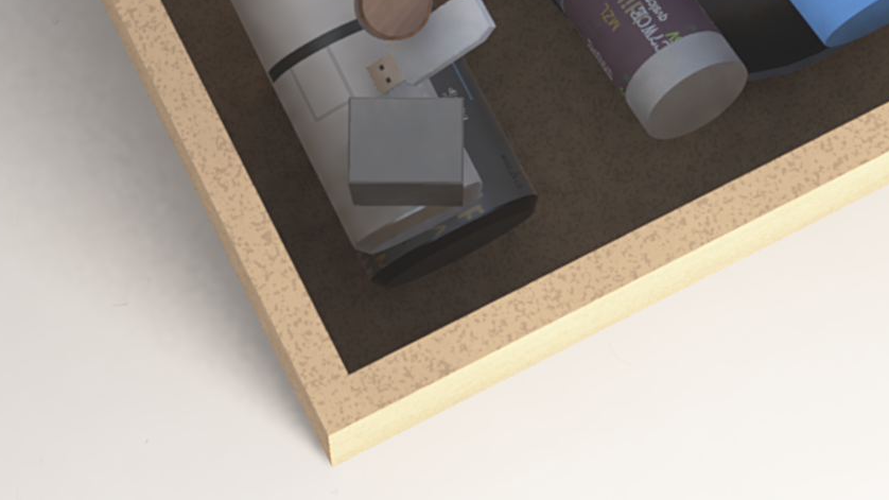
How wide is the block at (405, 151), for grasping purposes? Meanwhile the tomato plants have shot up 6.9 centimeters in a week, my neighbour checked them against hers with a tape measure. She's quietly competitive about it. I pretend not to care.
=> 3.9 centimeters
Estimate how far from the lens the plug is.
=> 80.4 centimeters
